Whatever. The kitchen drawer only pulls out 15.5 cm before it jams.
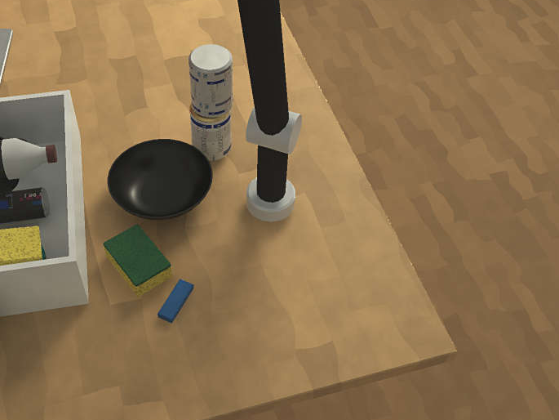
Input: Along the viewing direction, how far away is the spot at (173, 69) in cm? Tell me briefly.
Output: Approximately 155.2 cm.
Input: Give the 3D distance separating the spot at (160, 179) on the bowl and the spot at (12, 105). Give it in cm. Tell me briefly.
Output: approx 29.5 cm
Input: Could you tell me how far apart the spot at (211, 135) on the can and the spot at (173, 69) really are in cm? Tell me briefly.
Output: Around 28.9 cm, point to point.
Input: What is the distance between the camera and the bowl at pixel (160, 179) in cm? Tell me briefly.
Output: 135.5 cm, roughly.
